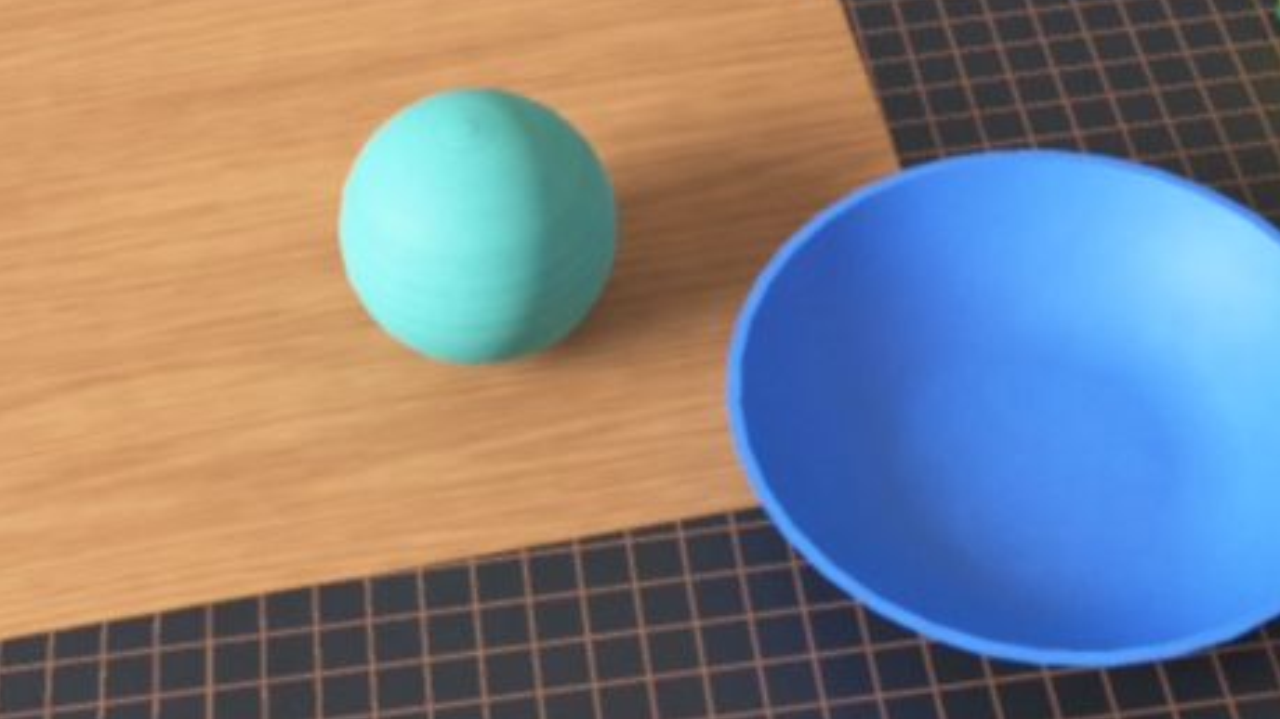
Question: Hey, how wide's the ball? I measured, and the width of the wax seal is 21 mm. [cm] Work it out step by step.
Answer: Distance from the camera ≈ 51.7 cm
Edge pixels: (341, 225), (614, 225)
Span in pixels = 614 - 341 = 273 px
Focal length ≈ 2150 px
True span = distance from the camera × span in pixels / focal length = 51.7 × 273 / 2150 = 6.6 cm
